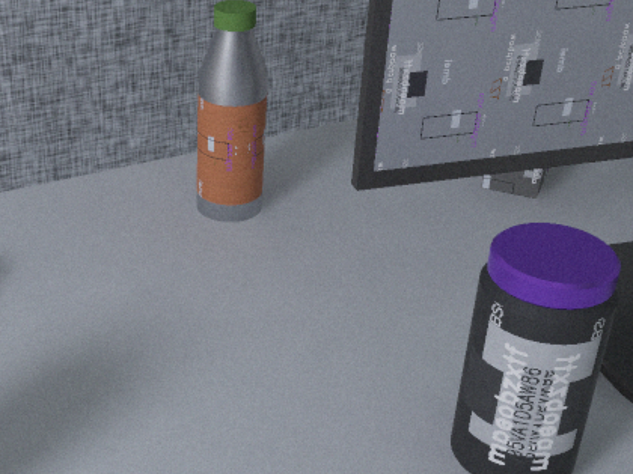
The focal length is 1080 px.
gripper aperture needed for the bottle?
4.9 centimetres.
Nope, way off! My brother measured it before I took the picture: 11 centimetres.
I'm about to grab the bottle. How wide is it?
11 centimetres.
